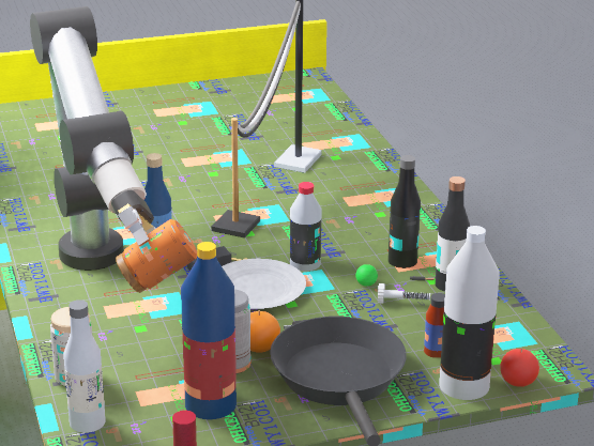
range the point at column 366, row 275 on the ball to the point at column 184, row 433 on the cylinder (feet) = 2
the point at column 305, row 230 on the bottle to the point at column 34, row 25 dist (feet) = 2
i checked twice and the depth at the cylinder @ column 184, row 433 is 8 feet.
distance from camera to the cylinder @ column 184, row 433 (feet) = 8
